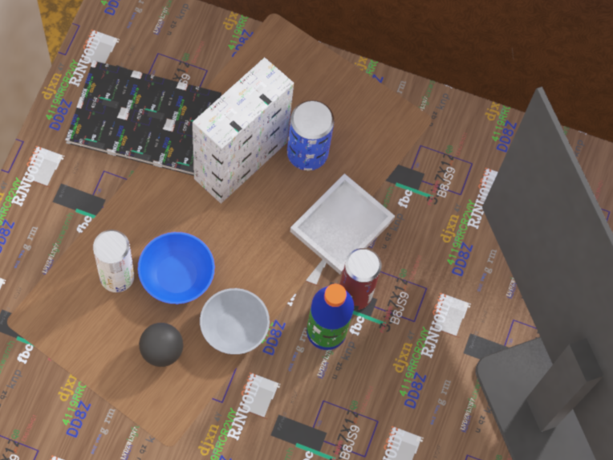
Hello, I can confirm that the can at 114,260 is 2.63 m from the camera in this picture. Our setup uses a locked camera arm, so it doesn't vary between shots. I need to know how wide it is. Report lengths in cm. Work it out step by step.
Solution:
Depth: about 263.0 cm (given)
Edge pixels: (96, 263), (130, 258)
Span in pixels = sqrt((130 - 96)^2 + (263 - 258)^2) = 34 px
Focal length: about 1400 px
Actual span = depth * span in pixels / focal length = 263.0 * 34 / 1400 = 6.4 cm
